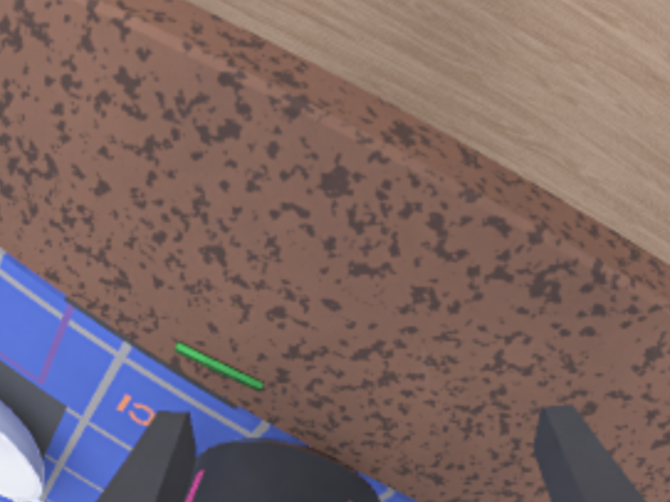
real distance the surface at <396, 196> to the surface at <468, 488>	12 cm
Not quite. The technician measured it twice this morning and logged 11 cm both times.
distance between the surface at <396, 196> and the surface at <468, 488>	11 cm
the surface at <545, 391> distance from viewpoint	15 cm
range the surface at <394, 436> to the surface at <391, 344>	4 cm
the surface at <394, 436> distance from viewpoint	17 cm
